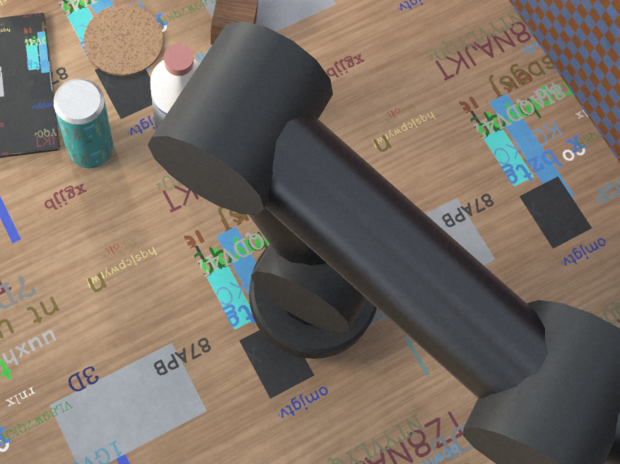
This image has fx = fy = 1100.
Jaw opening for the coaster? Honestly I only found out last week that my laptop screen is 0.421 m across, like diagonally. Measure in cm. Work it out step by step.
Depth ≈ 131.9 cm
Opposite edges: (84, 43), (162, 36)
Size in pixels = √((162 - 84)² + (43 - 36)²) = 78 px
Real size = depth × size in pixels / focal length = 131.9 × 78 / 1100 = 9.4 cm
